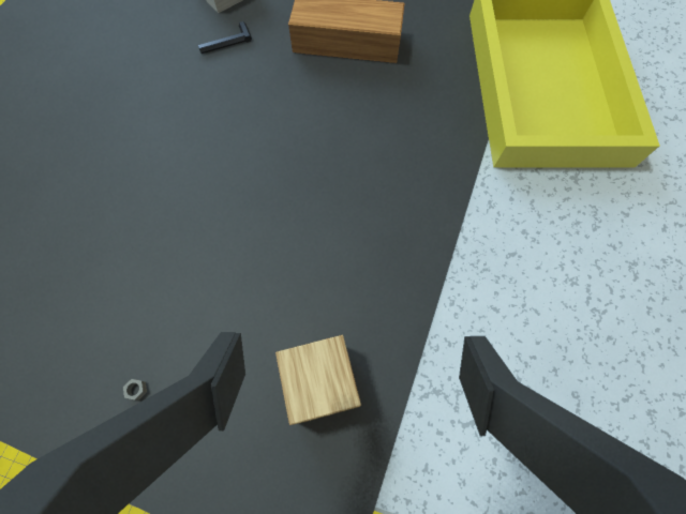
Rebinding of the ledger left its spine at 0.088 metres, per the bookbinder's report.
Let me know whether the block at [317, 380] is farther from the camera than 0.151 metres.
Yes

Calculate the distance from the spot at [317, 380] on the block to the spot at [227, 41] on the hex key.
0.261 metres

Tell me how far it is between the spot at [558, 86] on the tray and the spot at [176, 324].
0.303 metres

